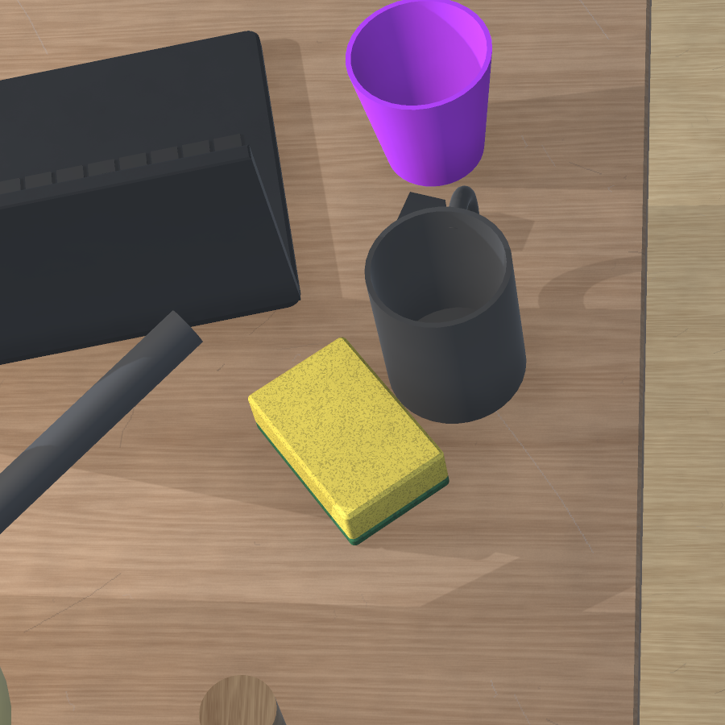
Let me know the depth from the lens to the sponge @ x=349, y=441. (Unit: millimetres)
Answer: 1156mm
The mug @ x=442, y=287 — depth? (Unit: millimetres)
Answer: 1210mm
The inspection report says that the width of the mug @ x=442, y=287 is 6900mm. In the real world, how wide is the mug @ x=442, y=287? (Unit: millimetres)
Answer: 6900mm can't be right. It looks like about 74mm.
